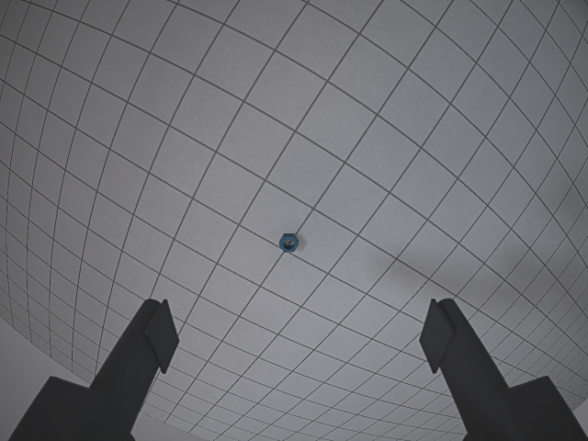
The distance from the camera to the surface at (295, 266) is 236 mm.
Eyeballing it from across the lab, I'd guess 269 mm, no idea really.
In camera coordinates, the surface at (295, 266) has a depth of 236 mm.
